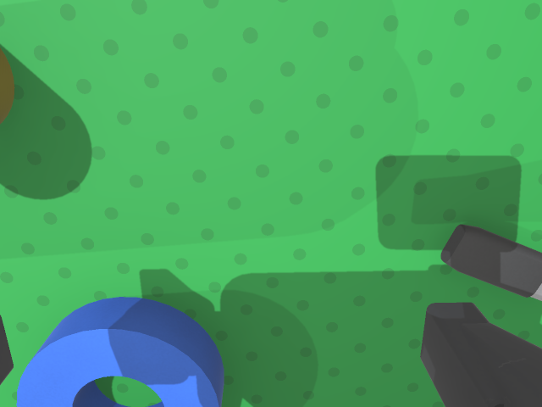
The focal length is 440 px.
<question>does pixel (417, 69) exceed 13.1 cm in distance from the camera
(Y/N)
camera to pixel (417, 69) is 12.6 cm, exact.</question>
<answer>N</answer>
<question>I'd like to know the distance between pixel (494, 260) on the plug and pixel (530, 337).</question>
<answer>4.2 cm</answer>
